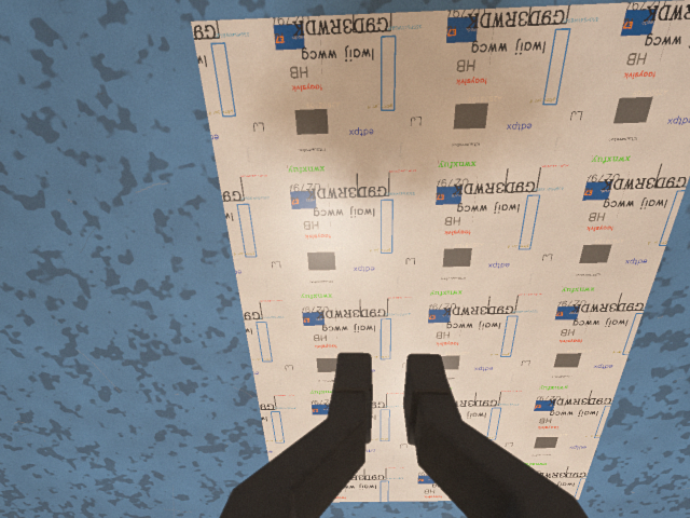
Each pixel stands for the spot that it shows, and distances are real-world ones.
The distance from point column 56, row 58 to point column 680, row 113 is 10.1 inches.
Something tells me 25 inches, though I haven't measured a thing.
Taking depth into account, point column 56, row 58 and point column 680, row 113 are 10.1 inches apart.
